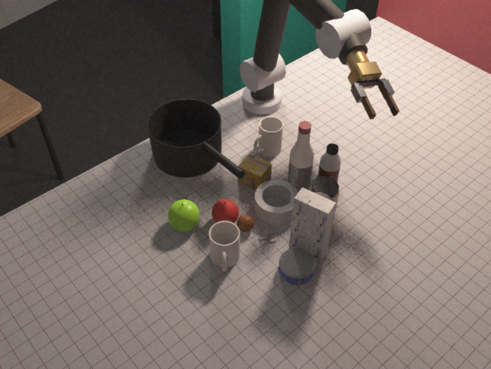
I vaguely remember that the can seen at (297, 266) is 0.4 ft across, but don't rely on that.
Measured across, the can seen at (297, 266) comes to 0.3 ft.
